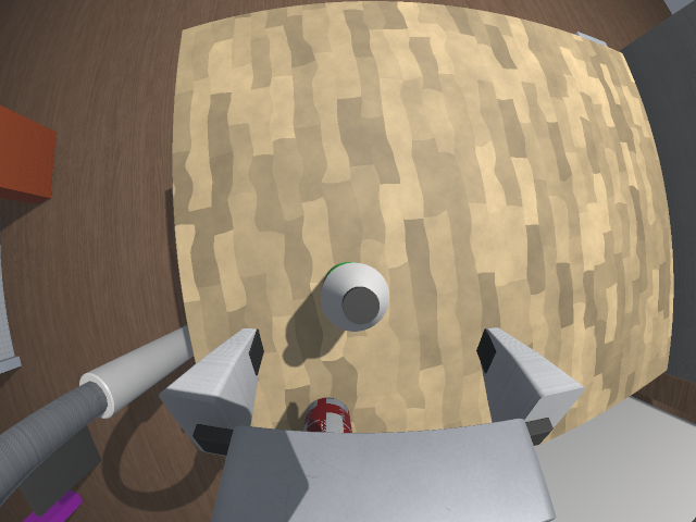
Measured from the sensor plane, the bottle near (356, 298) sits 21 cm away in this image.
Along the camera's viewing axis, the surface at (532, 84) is 38 cm out.
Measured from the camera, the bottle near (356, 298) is 21 cm away.
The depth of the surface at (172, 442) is 92 cm.
